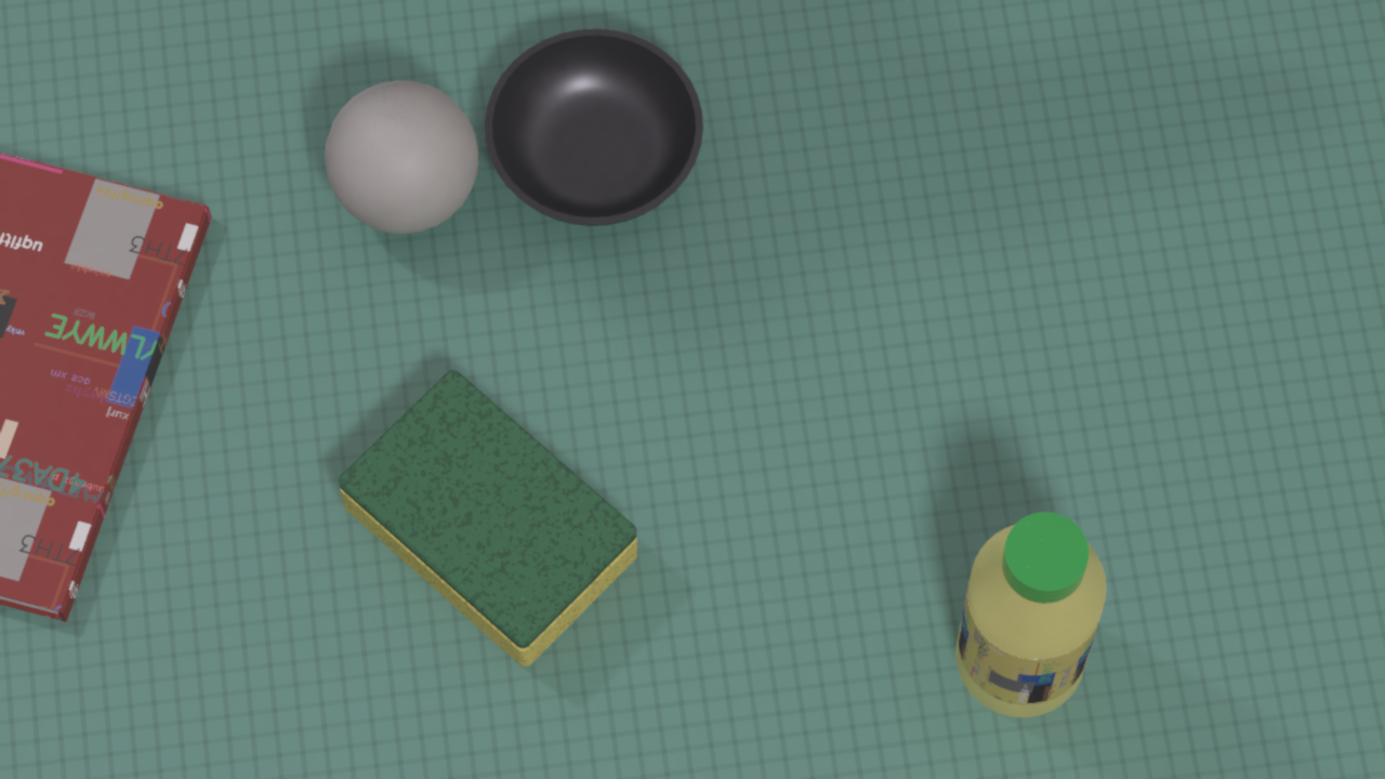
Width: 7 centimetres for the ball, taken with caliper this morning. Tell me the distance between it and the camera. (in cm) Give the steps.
Actual size = 7.0 cm (from the question)
Opposite edges: (325, 157), (477, 157)
Size in the image = 477 - 325 = 152 px
Focal length ≈ 3870 px
Distance from the camera = focal length · actual size / size in the image = 3870 · 7.0 / 152 = 178.2 cm
